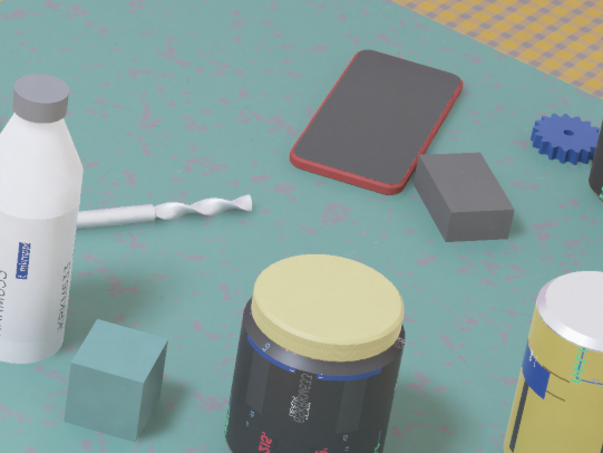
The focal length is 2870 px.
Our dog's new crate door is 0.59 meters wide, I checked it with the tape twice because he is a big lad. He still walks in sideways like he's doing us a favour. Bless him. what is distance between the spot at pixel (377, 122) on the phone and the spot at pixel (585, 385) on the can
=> Roughly 0.38 meters
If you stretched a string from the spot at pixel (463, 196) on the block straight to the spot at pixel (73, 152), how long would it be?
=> Roughly 0.32 meters
